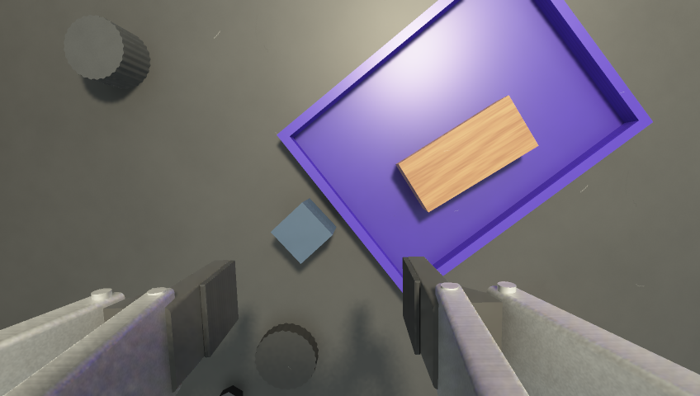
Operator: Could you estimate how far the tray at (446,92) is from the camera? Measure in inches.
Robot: 9.1 inches
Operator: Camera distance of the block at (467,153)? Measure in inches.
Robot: 8.4 inches
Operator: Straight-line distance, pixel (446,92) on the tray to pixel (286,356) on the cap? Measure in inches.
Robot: 8.8 inches
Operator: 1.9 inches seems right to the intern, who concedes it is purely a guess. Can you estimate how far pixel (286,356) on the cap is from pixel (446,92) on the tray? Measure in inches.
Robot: 8.8 inches
